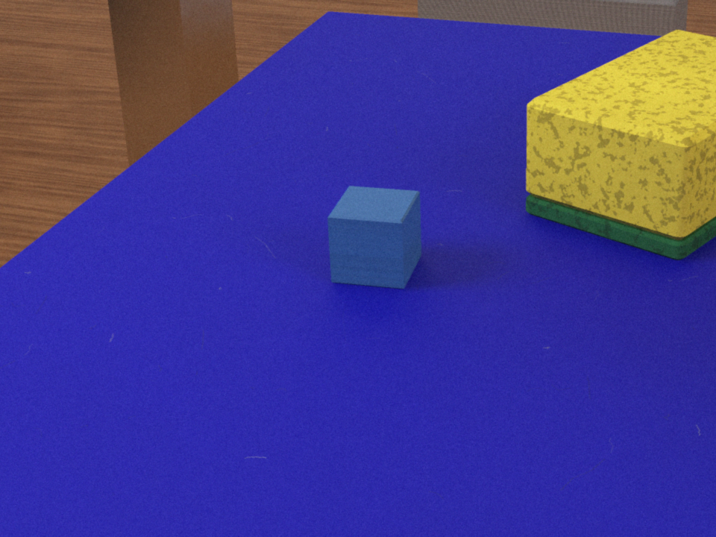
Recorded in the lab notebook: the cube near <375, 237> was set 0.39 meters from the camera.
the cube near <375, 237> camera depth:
0.39 meters
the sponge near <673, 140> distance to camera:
0.389 meters
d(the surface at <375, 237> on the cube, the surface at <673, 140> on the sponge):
0.087 meters
